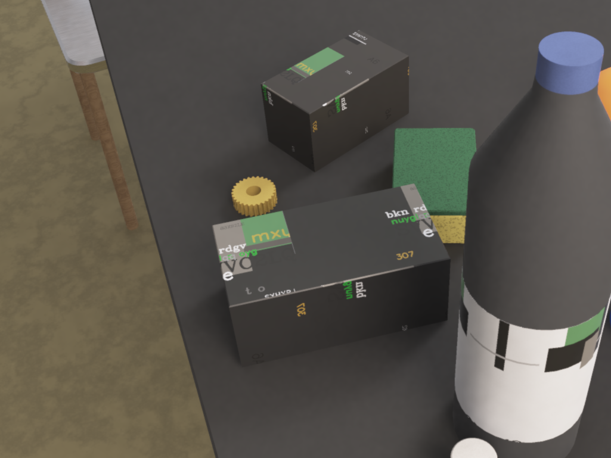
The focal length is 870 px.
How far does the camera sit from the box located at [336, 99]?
approx. 80.6 centimeters
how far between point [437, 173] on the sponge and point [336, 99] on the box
approx. 12 centimeters
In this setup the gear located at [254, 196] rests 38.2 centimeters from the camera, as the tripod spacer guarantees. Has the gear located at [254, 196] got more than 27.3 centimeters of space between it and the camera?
yes
